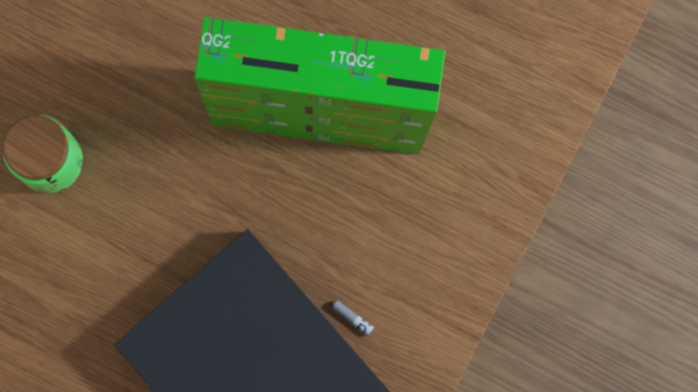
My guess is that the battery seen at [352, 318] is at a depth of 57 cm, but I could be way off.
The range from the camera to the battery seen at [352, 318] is 198 cm.
